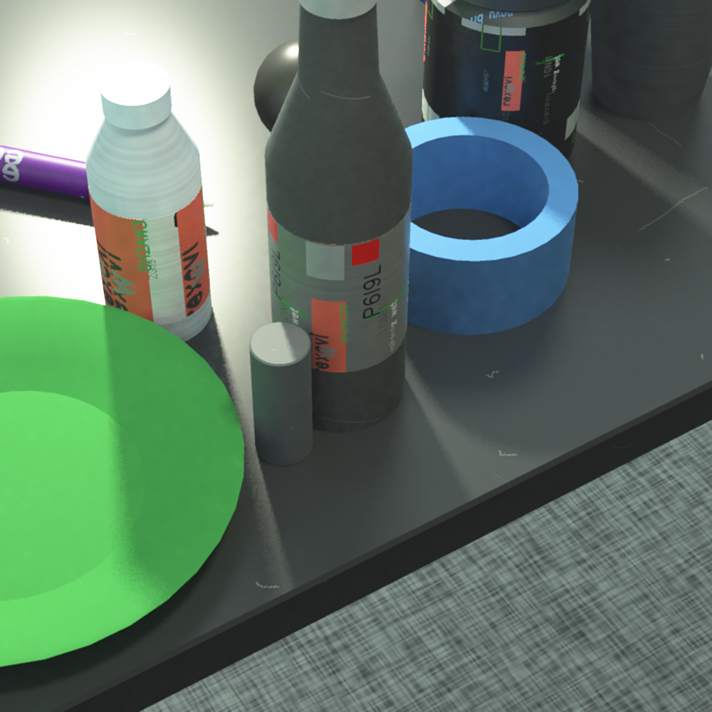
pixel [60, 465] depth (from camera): 77.7 centimetres
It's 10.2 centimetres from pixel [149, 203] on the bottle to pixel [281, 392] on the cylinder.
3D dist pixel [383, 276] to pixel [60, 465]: 16.8 centimetres
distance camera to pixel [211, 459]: 76.2 centimetres
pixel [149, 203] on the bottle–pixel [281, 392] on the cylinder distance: 10.2 centimetres
